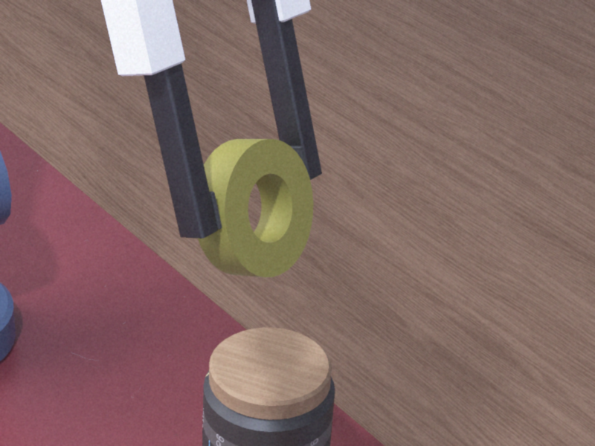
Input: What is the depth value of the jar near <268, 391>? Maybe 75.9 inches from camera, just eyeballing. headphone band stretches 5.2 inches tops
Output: It's 35.4 inches away.
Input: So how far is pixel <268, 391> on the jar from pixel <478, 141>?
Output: It comes to 73.2 inches.
